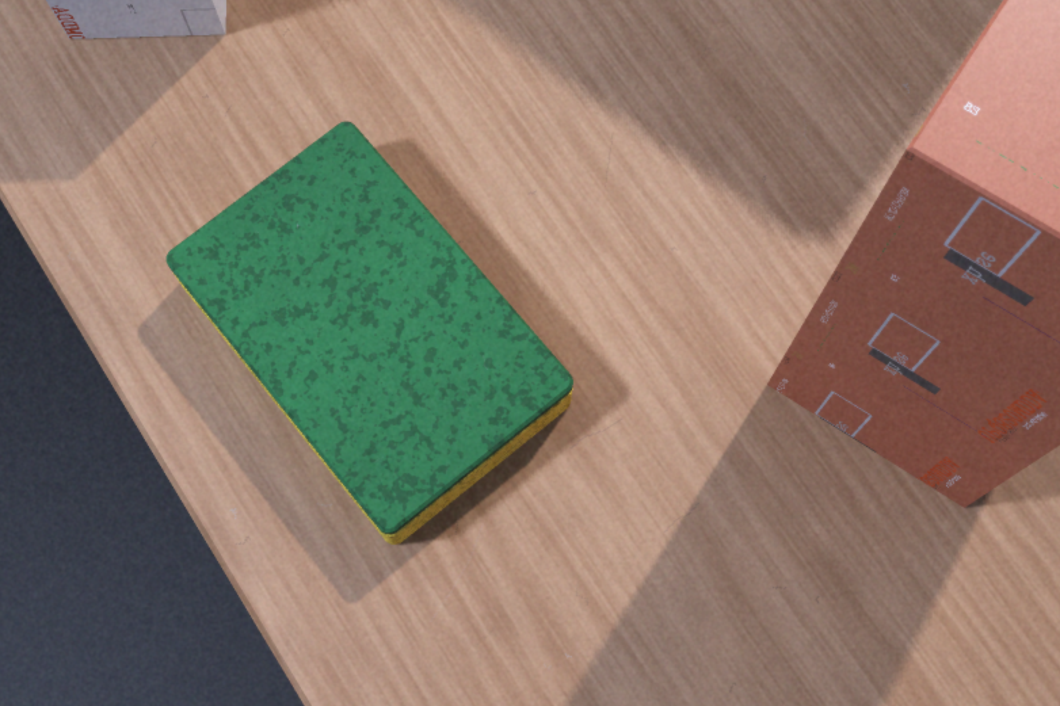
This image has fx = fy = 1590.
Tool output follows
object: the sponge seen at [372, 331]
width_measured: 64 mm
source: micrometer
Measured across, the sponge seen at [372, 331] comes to 64 mm.
